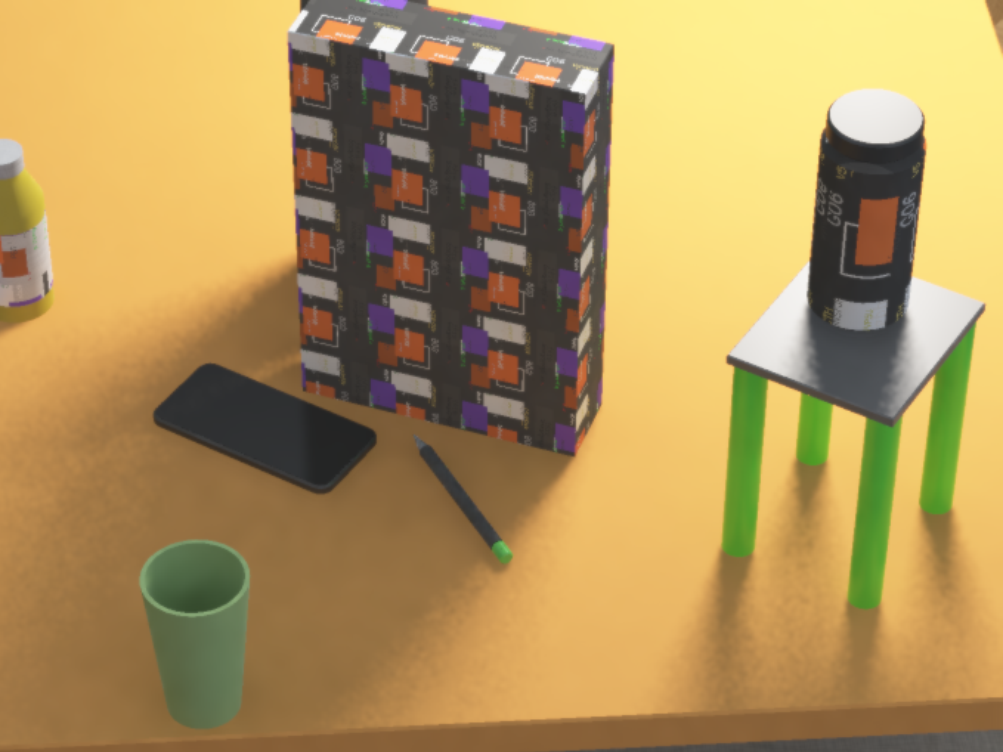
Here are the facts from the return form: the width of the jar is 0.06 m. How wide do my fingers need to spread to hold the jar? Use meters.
Width-wise, the jar comes in at 0.06 m.

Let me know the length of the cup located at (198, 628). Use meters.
The longest visible dimension of the cup located at (198, 628) is 0.11 m.

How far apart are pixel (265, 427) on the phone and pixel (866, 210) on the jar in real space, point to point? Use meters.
The Euclidean distance from pixel (265, 427) on the phone to pixel (866, 210) on the jar measures 0.45 m.

